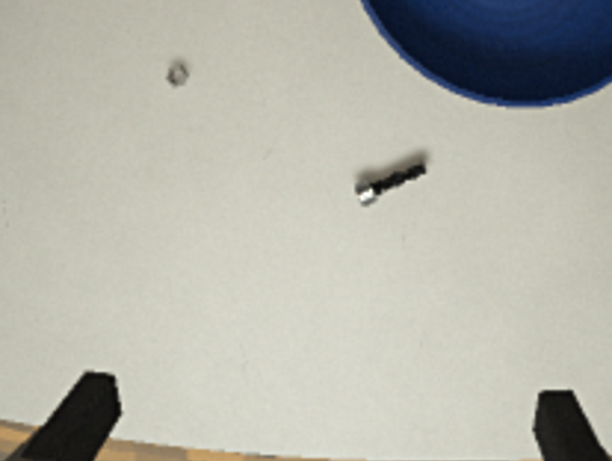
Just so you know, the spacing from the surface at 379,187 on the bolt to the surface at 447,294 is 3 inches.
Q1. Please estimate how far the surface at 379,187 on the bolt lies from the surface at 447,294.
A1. 3 inches

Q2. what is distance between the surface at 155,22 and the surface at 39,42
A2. 2.8 inches

